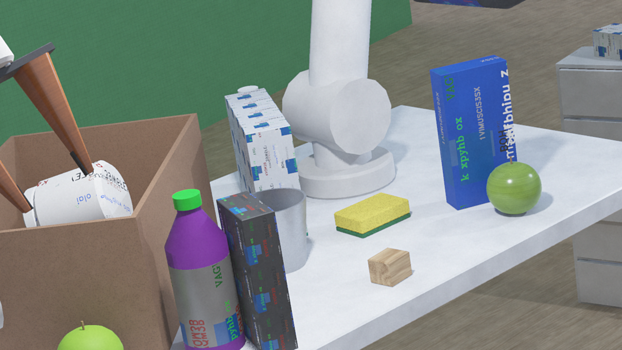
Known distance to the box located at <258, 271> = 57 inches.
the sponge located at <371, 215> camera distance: 70.1 inches.
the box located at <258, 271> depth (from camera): 57 inches.
